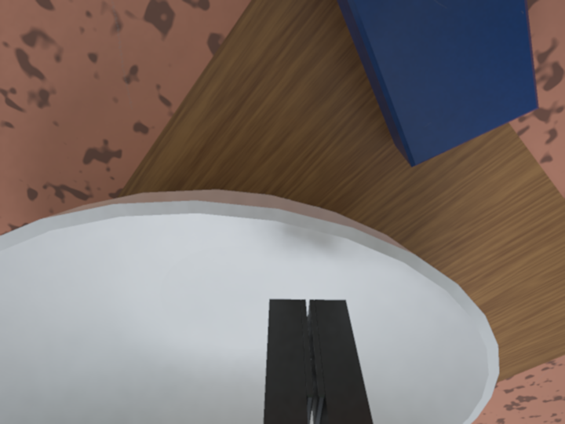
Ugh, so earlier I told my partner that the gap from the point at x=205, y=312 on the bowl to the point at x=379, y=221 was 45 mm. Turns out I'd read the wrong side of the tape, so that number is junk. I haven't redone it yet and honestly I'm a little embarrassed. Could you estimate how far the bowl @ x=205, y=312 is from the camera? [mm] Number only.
155
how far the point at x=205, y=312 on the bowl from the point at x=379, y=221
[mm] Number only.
94
